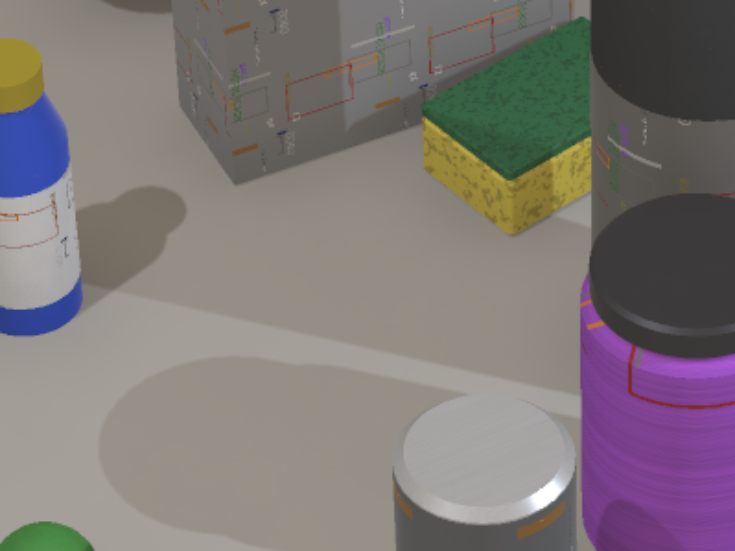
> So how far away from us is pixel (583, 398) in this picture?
about 1.93 m
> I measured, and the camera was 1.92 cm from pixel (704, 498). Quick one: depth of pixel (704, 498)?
That 1.92 cm doesn't fit this picture. I'd estimate 1.92 m.
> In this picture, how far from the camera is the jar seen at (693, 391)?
about 1.88 m
